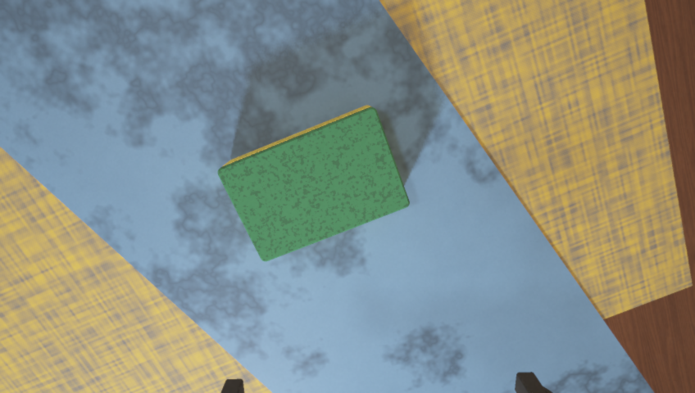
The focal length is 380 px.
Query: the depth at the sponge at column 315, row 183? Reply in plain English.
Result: About 219 mm from the camera.
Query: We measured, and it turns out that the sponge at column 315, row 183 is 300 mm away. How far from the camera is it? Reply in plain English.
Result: The depth is 300 mm.
